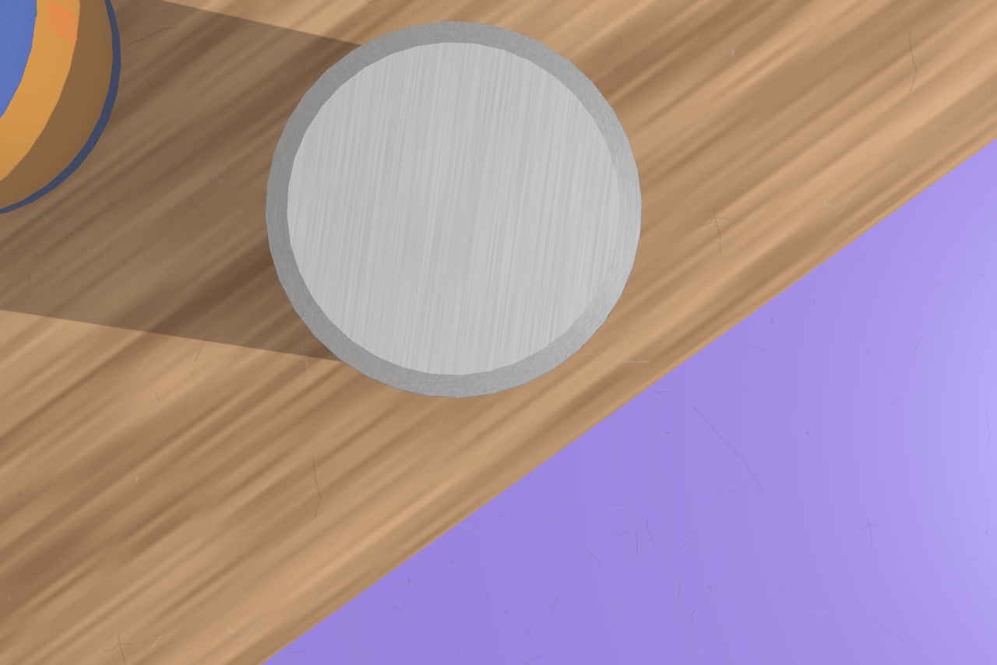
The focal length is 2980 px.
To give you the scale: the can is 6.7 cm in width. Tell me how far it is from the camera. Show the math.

Real span ≈ 6.7 cm, as given
Edges: (285, 293), (620, 125)
Span in the image = √((620 − 285)² + (293 − 125)²) = 375 px
Distance from the camera = focal length × real span ÷ span in the image = 2980 × 6.7 ÷ 375 = 53.2 cm
